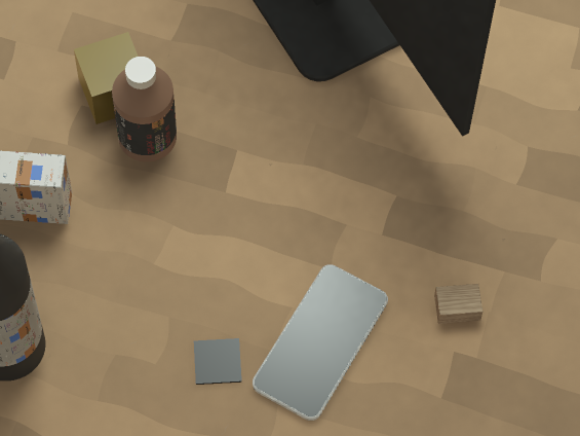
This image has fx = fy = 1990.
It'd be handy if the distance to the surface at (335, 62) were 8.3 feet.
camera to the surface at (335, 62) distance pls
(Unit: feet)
roughly 7 feet
